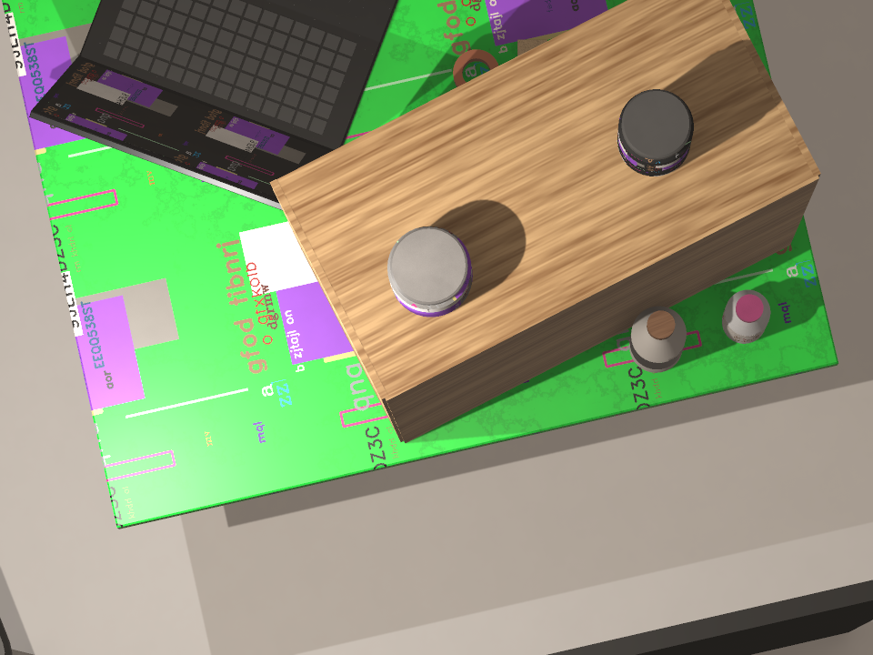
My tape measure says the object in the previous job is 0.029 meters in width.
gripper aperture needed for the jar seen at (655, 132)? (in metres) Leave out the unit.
0.07

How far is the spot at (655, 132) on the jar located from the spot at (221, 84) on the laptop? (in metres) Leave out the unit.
0.81

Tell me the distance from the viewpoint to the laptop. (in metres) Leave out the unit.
4.89

